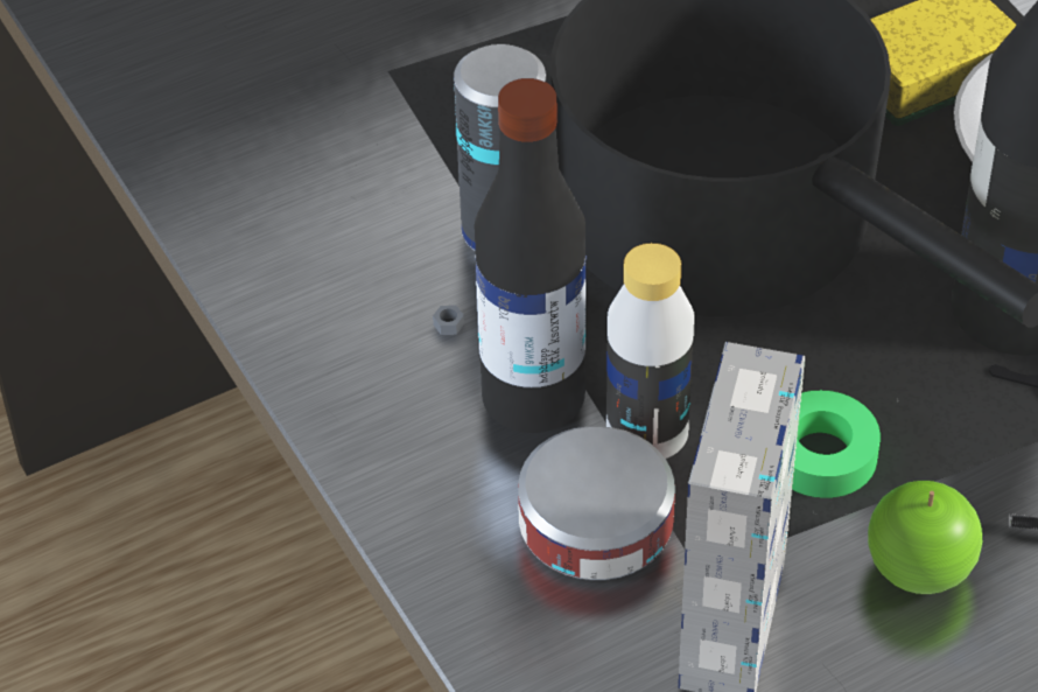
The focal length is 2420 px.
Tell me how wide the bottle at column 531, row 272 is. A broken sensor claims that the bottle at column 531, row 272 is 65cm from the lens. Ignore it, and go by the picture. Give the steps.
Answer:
Distance from the camera ≈ 129.6 cm
Edge pixels: (476, 255), (584, 255)
Apparent size = 584 - 476 = 108 px
Actual size = distance from the camera * apparent size / focal length = 129.6 * 108 / 2420 = 5.8 cm
